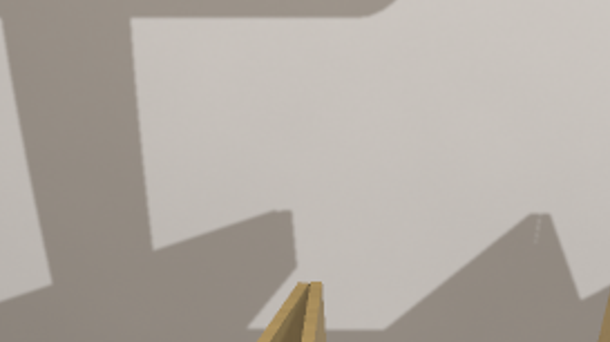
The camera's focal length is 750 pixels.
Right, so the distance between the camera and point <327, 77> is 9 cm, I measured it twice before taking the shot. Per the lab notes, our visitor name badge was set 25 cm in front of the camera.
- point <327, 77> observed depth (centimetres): 9
